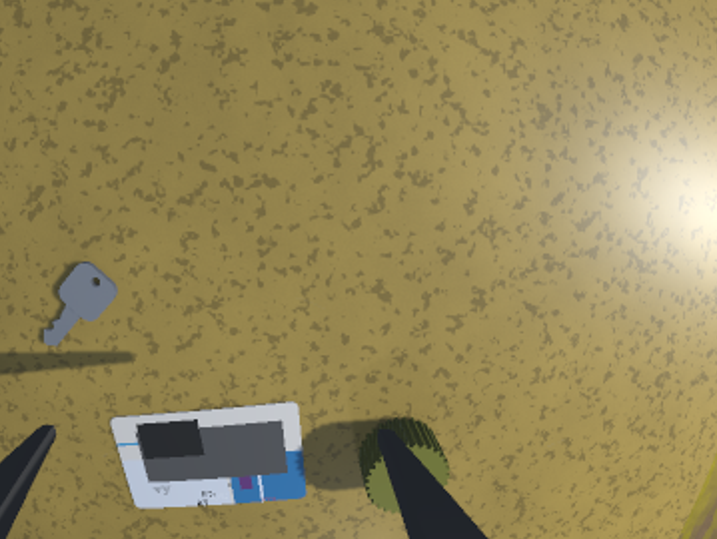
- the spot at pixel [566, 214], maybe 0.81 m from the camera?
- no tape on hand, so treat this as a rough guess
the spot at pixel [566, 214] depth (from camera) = 0.22 m
